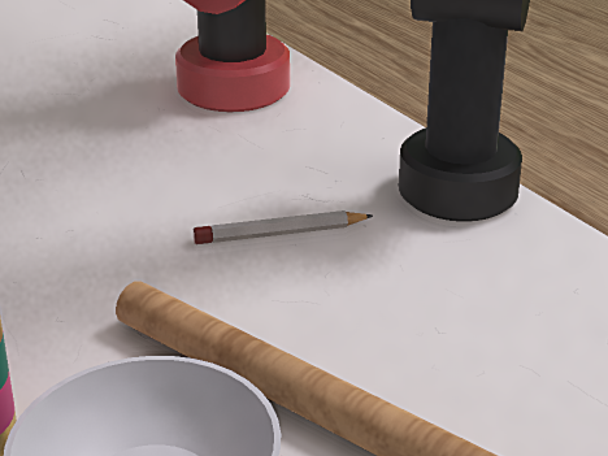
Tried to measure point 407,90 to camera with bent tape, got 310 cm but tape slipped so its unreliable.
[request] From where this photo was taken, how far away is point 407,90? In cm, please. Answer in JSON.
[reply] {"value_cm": 252.9}
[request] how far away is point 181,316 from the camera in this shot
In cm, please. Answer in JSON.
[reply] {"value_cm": 60.3}
